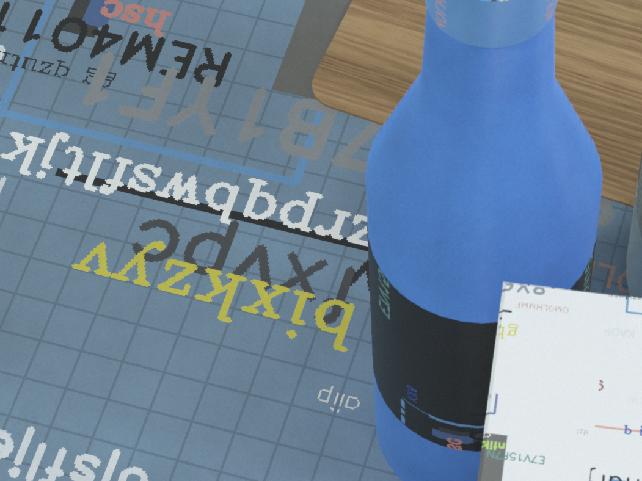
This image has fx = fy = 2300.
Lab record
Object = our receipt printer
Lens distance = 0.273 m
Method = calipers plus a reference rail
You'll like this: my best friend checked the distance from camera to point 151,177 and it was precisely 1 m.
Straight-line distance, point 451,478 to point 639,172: 0.142 m.
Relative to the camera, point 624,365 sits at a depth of 0.693 m.
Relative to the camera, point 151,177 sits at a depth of 1 m.
